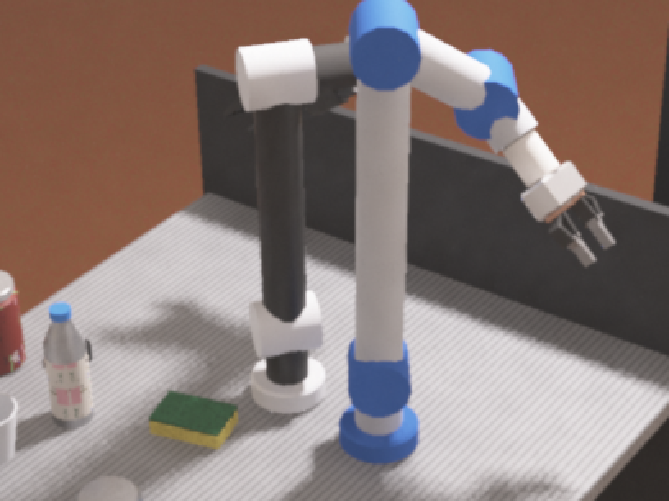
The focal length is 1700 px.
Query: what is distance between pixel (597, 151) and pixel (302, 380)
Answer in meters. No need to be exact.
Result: about 2.4 m
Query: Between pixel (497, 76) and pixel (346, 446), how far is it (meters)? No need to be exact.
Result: about 0.5 m
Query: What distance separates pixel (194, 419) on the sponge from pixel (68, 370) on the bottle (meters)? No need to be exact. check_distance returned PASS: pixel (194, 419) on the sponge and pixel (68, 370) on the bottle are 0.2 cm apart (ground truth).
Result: It looks closer to 0.2 m, so I'd double-check that 0.2 cm.
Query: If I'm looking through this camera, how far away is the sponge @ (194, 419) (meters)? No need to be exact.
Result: about 2.3 m
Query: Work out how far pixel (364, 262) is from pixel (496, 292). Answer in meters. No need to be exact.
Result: about 0.5 m
